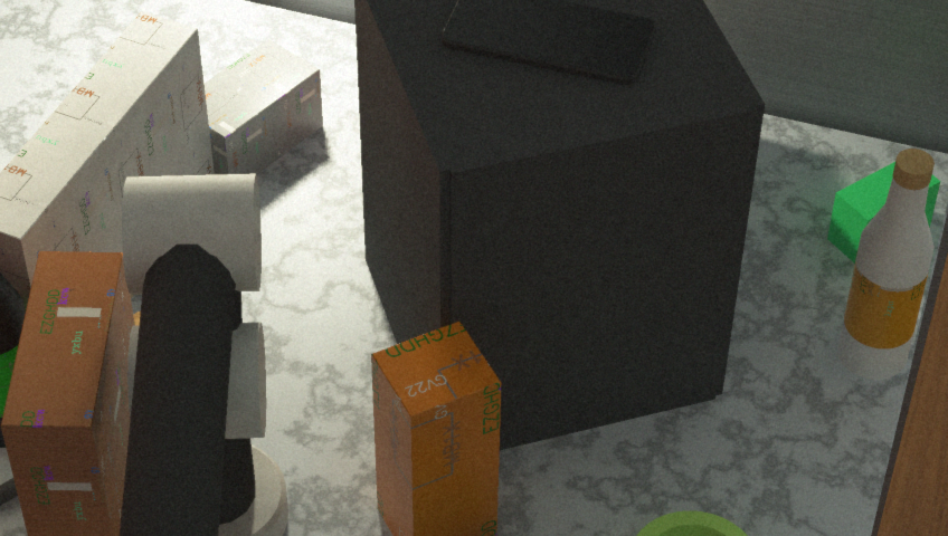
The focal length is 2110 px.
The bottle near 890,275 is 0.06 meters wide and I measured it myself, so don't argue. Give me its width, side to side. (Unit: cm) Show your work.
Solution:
Actual size = 6.0 cm, as given
So the width is 6.0 cm.
